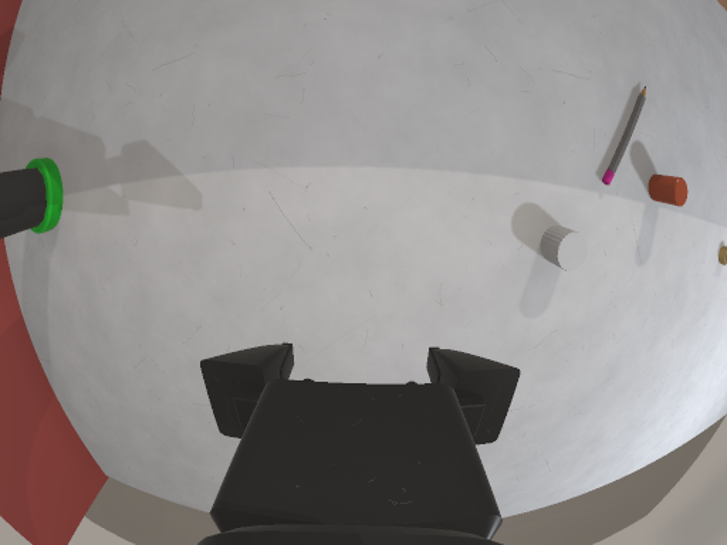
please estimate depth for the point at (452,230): I'd estimate 0.239m.
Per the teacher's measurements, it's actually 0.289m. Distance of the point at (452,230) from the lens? The depth is 0.289m.
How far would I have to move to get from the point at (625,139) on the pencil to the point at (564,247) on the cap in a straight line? It comes to 0.169m.
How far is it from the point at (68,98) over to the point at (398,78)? It comes to 0.428m.
